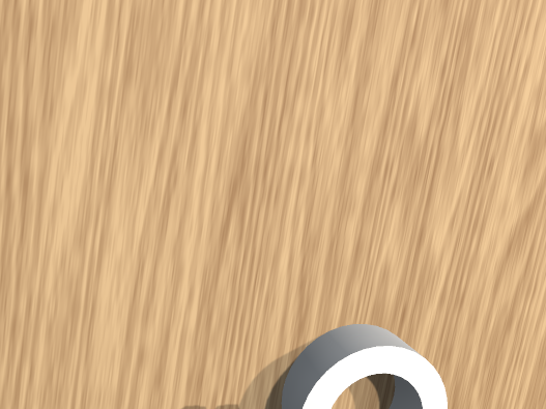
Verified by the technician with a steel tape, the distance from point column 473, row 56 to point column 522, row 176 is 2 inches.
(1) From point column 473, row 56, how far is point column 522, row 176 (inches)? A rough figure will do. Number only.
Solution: 2
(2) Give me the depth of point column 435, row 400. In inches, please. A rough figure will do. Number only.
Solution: 7
